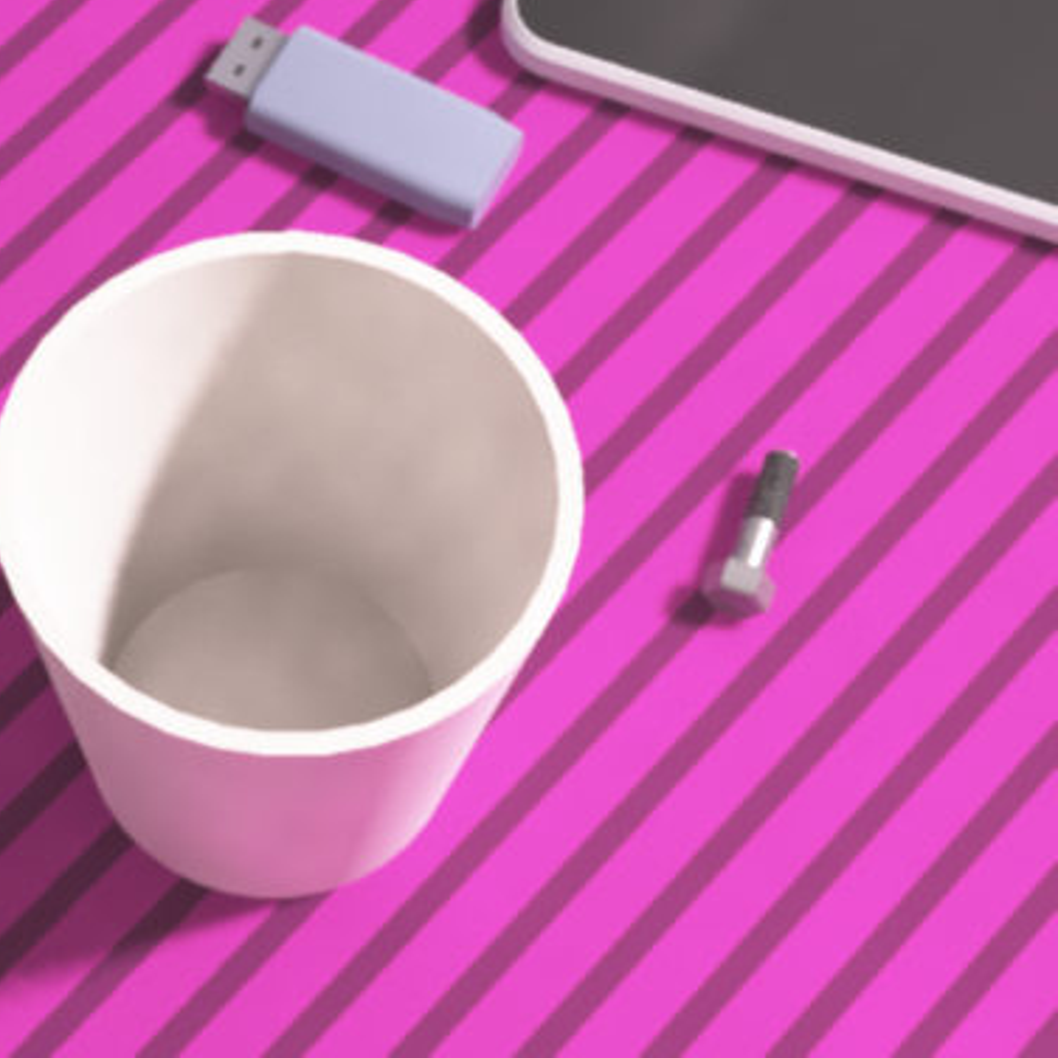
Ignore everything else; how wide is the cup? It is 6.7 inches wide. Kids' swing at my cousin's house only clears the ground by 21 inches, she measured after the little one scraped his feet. 6.7 inches
